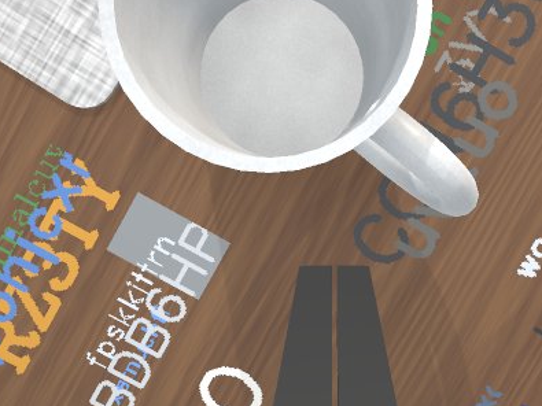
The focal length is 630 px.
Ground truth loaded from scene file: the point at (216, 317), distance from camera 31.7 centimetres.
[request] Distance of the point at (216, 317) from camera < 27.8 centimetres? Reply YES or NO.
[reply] NO
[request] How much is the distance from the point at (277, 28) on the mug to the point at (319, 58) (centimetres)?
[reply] 2.4 centimetres
